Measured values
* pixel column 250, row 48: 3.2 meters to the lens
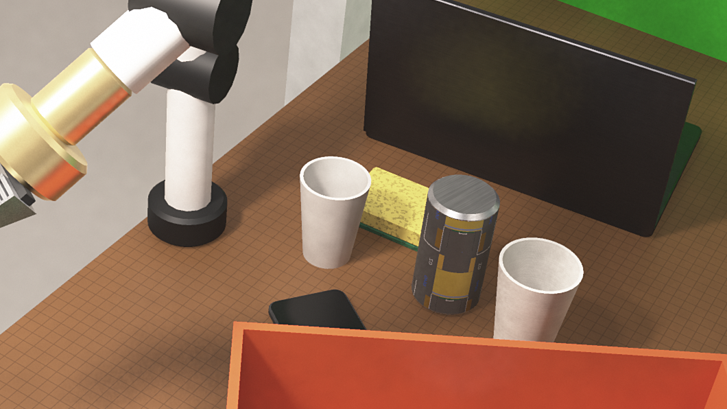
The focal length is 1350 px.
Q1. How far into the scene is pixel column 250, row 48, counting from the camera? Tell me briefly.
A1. 3.2 meters.

